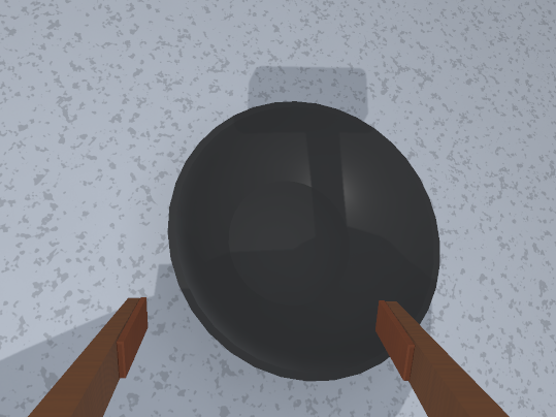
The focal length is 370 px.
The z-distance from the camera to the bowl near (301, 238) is 193 mm.
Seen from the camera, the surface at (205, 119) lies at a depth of 203 mm.
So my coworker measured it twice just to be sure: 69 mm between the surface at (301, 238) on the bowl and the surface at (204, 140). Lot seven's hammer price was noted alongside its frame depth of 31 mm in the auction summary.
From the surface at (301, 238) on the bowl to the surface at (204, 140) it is 69 mm.
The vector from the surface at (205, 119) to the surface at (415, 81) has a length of 137 mm.
